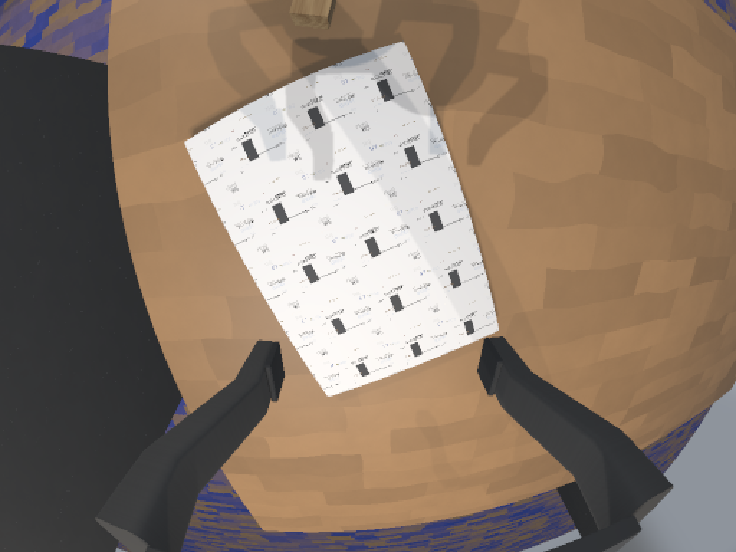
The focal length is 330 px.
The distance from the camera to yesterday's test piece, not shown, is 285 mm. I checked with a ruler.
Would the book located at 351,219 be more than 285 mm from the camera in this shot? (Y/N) N
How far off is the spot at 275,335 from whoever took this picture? 275 mm
